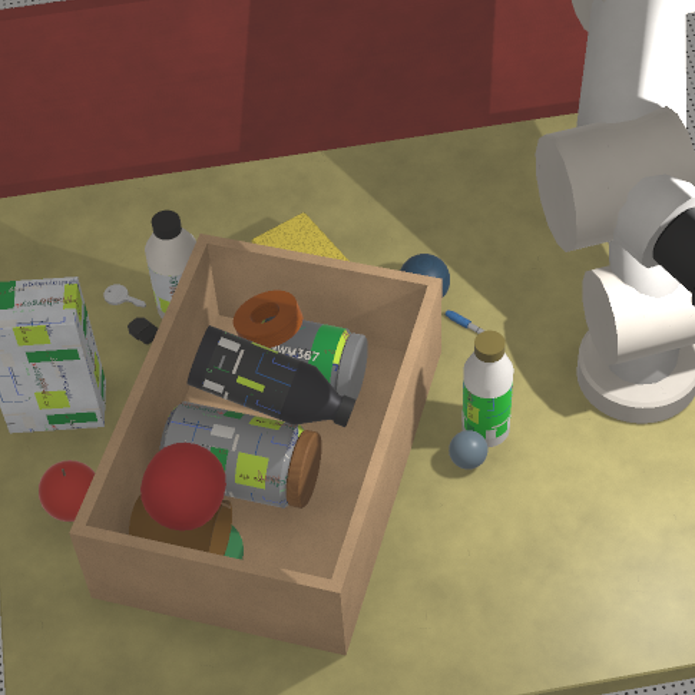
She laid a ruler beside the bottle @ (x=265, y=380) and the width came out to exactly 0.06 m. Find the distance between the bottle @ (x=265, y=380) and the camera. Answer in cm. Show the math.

True size ≈ 6.0 cm (your figure)
Edge pixels: (262, 413), (284, 354)
Size in pixels = √((284 - 262)² + (413 - 354)²) = 63 px
Focal length ≈ 1650 px
Distance = focal length × true size / size in pixels = 1650 × 6.0 / 63 = 157.1 cm
